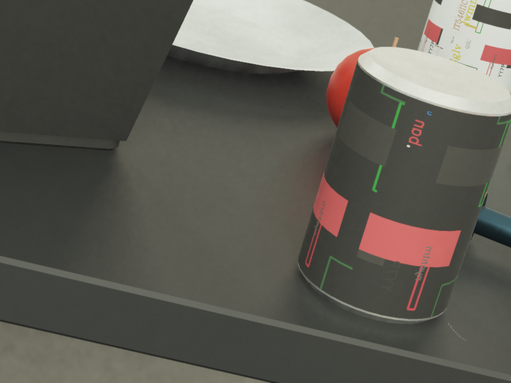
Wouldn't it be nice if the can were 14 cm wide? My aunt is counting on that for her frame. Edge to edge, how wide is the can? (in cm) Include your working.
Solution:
Depth ≈ 56.8 cm
Endpoints: (326, 161), (479, 212)
Size in the image = sqrt((479 - 326)^2 + (212 - 161)^2) = 161 px
Focal length ≈ 1260 px
Actual size = depth * size in the image / focal length = 56.8 * 161 / 1260 = 7.3 cm
